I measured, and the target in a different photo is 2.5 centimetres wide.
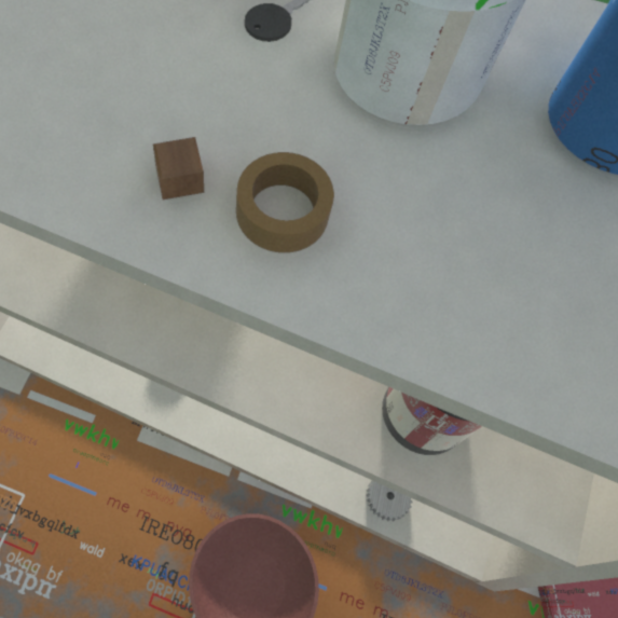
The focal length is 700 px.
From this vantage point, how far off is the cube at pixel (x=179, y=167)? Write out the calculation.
Real size: about 2.2 cm
Edges: (156, 172), (201, 164)
Apparent size = sqrt((201 - 156)^2 + (172 - 164)^2) = 46 px
Depth = focal length * real size / apparent size = 700 * 2.2 / 46 = 33.5 cm
